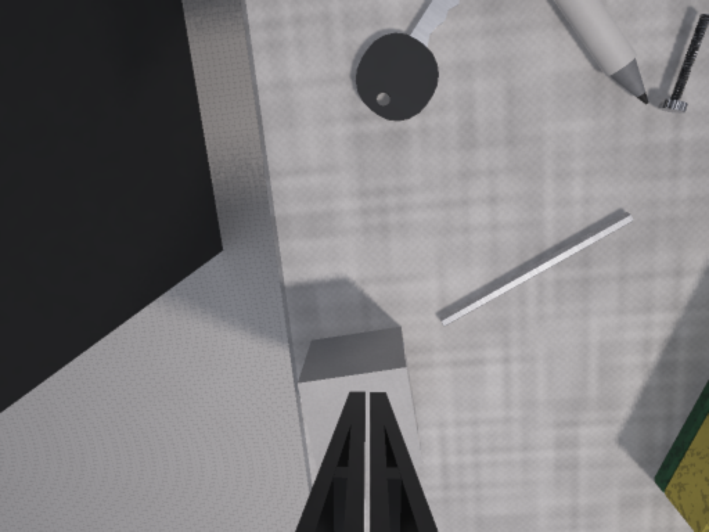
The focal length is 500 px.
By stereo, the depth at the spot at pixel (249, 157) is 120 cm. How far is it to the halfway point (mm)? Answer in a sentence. Going by the figure you gave, it's 600 mm.
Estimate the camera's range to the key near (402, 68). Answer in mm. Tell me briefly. Depth: 166 mm.
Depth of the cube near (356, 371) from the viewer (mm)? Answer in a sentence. It's 161 mm away.
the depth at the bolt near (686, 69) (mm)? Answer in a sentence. The depth is 161 mm.
